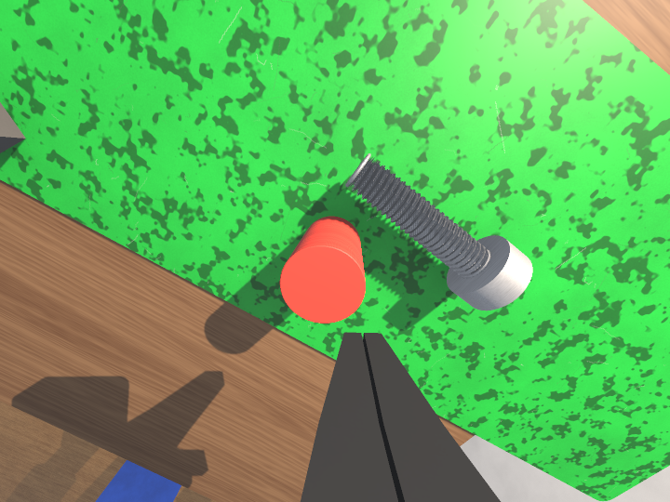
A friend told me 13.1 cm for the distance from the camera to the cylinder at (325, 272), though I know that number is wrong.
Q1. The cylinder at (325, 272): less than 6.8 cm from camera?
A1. No

